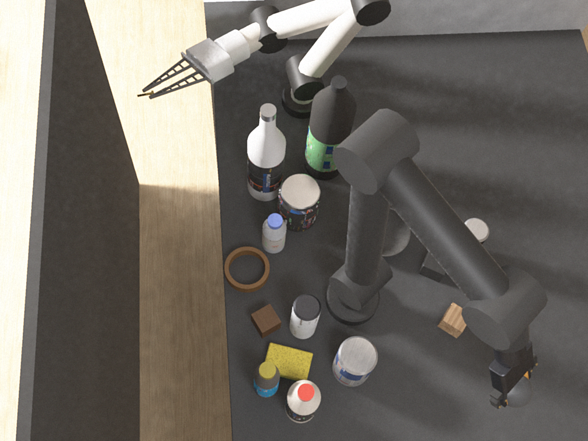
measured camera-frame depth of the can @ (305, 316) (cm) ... 132.6
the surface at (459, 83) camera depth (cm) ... 173.3
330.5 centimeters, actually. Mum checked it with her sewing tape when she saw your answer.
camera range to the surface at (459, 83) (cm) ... 330.5
